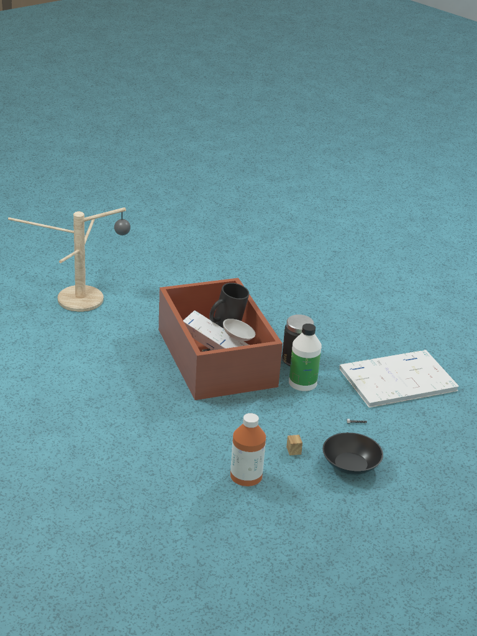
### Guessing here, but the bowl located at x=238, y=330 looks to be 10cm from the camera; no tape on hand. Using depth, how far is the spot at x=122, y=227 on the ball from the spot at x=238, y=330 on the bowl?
38cm

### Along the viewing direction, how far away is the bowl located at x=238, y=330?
253cm

